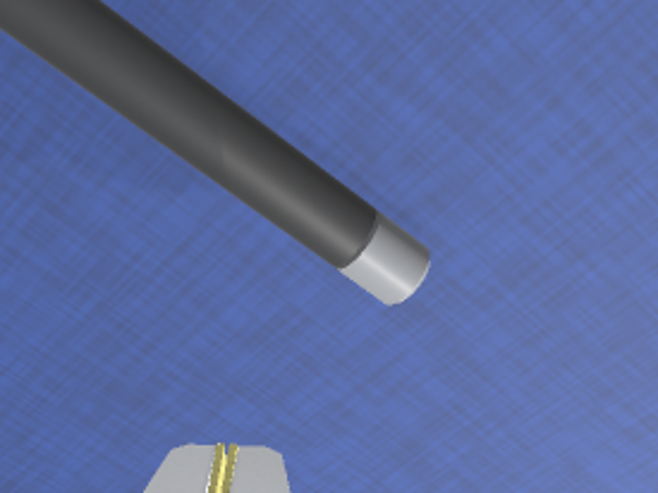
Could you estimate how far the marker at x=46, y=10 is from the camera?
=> Approximately 5.6 inches.
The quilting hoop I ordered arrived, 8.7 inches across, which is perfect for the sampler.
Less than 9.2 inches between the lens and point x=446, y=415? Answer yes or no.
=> yes
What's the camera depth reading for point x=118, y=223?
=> 7 inches or so.
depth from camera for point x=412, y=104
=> The depth is 6.3 inches.
